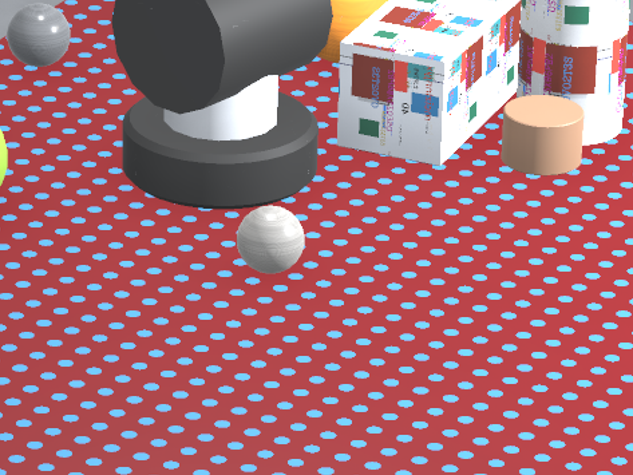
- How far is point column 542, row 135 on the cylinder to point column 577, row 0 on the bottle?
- Approximately 9 cm.
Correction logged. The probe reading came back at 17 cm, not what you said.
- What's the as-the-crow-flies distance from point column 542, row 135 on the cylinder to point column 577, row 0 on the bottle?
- 17 cm.
